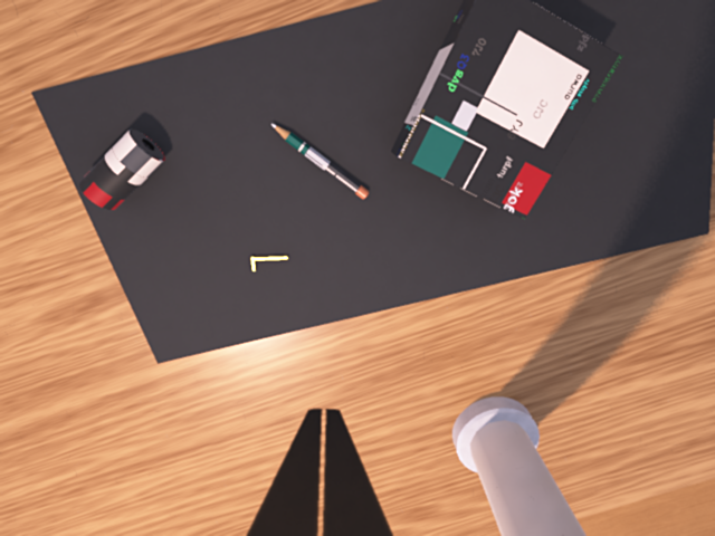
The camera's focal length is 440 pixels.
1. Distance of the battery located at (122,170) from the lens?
I'd estimate 34.5 cm.
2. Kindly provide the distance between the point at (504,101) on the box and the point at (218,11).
I'd say 22.8 cm.
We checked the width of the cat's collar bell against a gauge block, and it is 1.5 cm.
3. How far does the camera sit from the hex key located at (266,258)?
It's roughly 40.6 cm from the lens.
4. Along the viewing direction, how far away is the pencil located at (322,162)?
37.4 cm.
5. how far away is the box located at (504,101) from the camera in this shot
It's 32.6 cm away.
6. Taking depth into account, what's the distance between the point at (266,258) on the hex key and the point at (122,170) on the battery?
About 13.5 cm.
